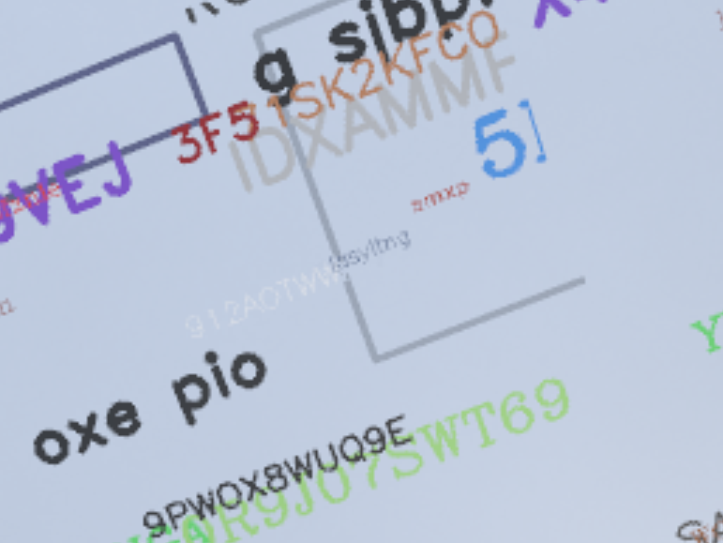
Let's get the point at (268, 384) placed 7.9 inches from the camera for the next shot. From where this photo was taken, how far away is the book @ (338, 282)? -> about 5.8 inches
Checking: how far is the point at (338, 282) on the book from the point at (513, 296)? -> about 0.8 inches
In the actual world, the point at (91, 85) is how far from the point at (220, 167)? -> about 0.7 inches
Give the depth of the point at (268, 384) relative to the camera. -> about 5.8 inches
